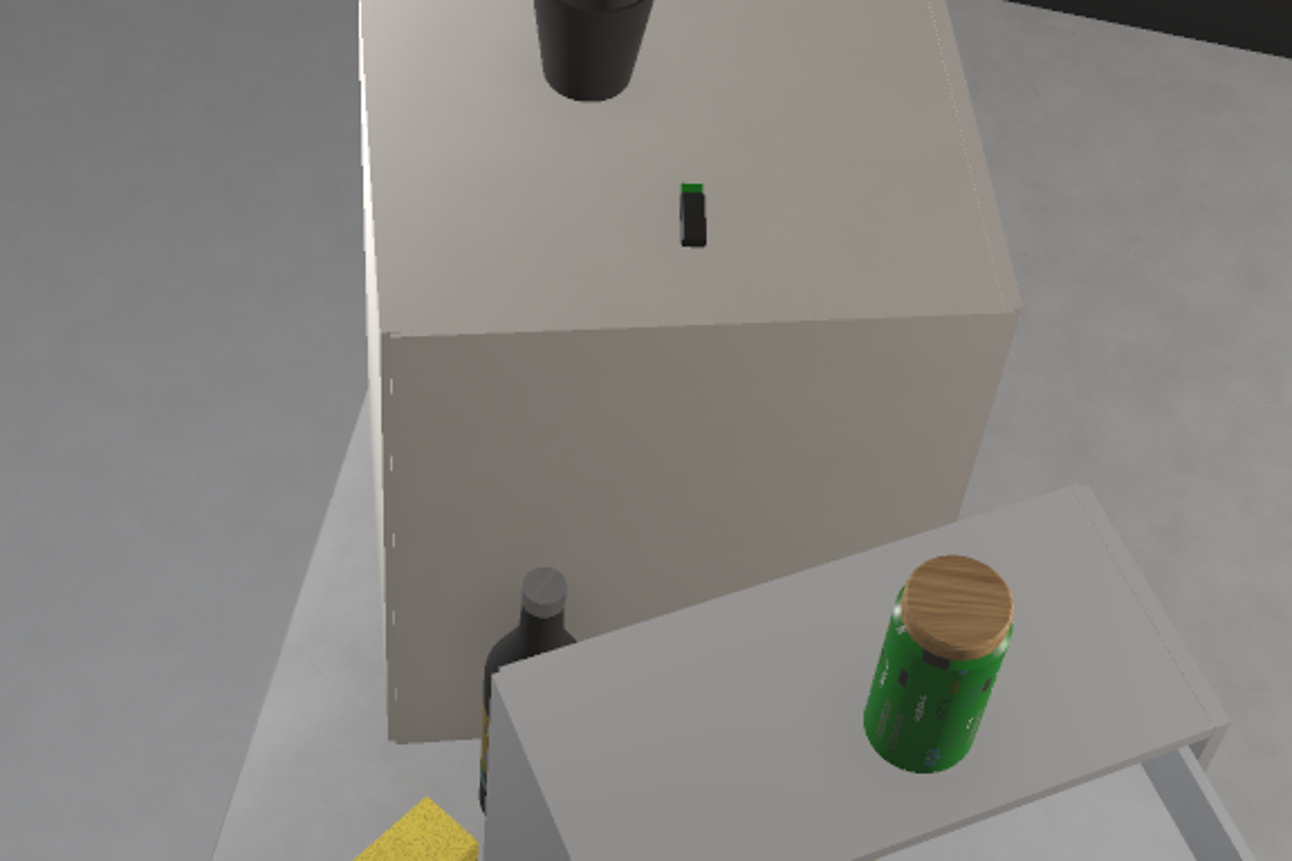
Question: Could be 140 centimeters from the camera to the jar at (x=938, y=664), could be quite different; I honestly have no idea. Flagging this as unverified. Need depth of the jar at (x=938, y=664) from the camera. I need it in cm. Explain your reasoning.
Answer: Physical size ≈ 6.9 cm
Opposite edges: (882, 648), (994, 680)
Size in pixels = √((994 - 882)² + (680 - 648)²) = 116 px
Focal length ≈ 2500 px
Distance from the camera = focal length × physical size / size in pixels = 2500 × 6.9 / 116 = 148.7 cm
